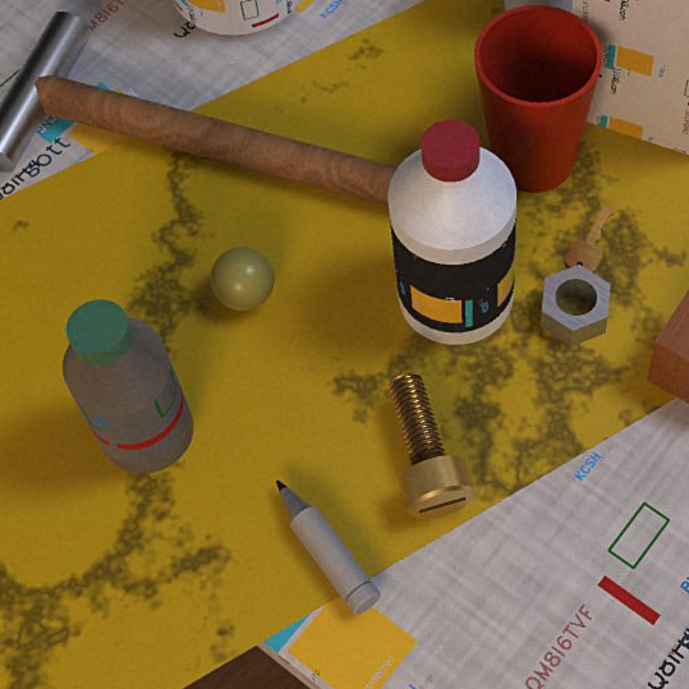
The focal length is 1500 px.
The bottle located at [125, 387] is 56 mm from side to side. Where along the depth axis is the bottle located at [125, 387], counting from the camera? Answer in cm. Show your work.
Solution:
Real span = 5.6 cm (as stated)
Endpoints: (80, 408), (170, 363)
Span in the image = sqrt((170 - 80)^2 + (408 - 363)^2) = 101 px
Distance = focal length * real span / span in the image = 1500 * 5.6 / 101 = 83.2 cm
